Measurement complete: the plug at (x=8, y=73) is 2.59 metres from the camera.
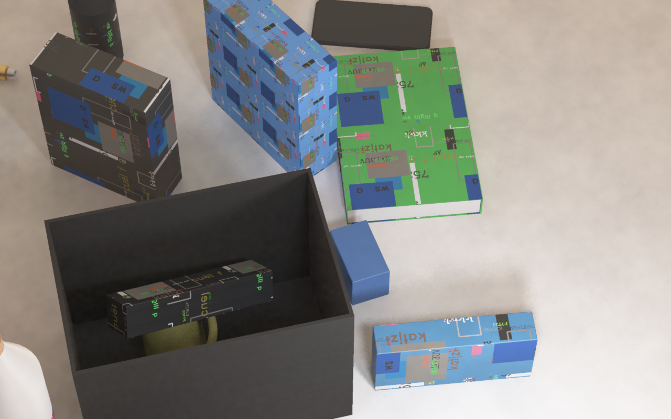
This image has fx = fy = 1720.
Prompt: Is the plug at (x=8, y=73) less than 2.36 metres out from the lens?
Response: No

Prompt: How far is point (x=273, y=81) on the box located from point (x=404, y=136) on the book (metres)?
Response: 0.24

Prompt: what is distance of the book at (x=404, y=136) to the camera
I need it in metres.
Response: 2.5

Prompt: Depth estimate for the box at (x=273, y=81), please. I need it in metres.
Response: 2.36

